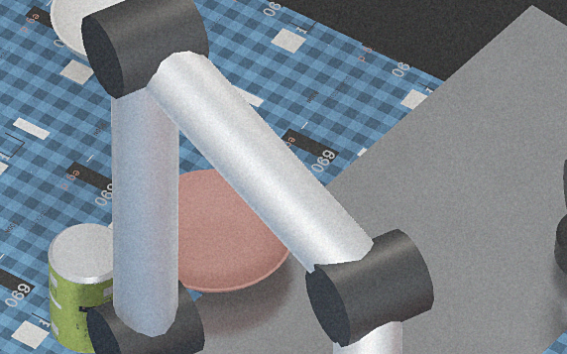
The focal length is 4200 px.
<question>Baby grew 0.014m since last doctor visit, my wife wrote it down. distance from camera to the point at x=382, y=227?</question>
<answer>4.1m</answer>
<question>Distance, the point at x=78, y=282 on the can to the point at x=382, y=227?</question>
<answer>0.3m</answer>
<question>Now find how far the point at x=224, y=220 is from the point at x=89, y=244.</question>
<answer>0.2m</answer>
